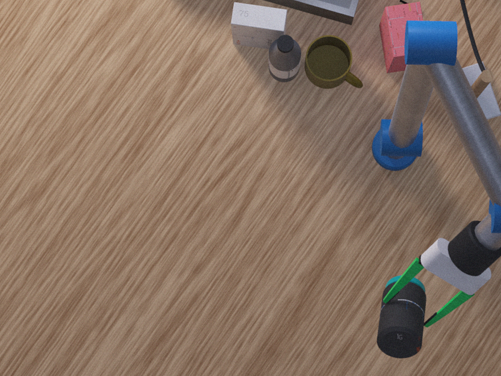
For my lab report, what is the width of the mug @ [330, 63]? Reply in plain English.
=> That'd be about 0.09 m.
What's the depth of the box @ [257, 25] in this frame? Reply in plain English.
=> Approximately 2.79 m.
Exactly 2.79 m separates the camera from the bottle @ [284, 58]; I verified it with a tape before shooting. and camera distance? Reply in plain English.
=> From what you told me, 2.79 m.
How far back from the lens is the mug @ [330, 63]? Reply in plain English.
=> The depth is 2.96 m.
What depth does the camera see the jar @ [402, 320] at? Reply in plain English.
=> 2.58 m.
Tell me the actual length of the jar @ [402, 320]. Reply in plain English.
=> 0.13 m.
